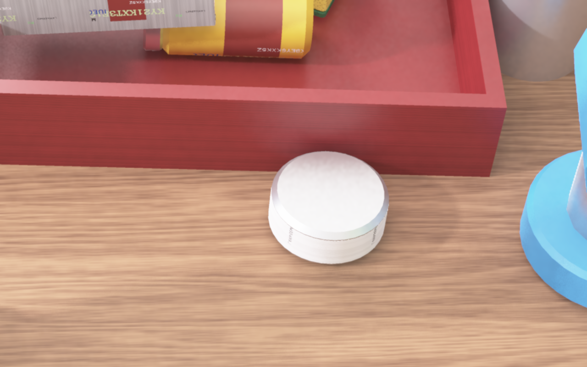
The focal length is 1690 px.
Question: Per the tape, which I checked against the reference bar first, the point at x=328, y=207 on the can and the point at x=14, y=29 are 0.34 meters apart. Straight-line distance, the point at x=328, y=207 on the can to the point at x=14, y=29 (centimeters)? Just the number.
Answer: 34

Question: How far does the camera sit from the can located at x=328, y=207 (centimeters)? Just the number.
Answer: 149

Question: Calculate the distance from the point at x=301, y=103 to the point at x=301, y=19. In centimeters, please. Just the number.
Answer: 14

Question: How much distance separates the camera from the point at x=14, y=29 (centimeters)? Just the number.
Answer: 156

